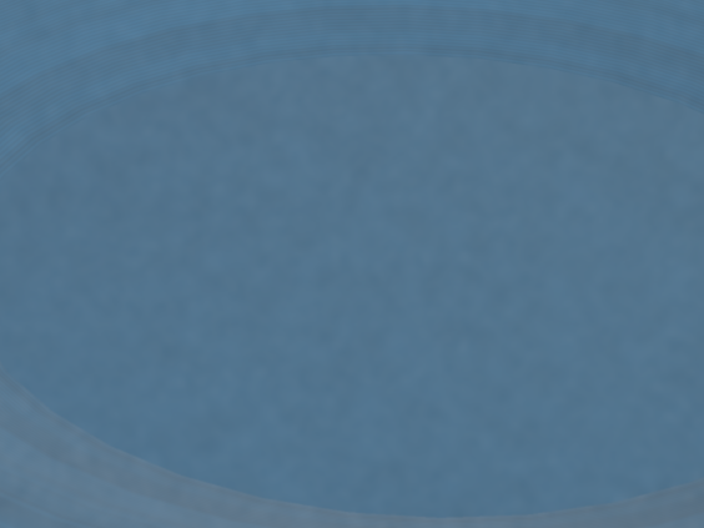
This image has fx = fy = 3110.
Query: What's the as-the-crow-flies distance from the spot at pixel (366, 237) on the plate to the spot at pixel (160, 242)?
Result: Approximately 3.2 centimetres.
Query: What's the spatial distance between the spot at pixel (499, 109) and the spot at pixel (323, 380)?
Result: I get 9 centimetres.
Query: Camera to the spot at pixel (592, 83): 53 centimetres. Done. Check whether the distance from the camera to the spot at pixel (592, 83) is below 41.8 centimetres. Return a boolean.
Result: false
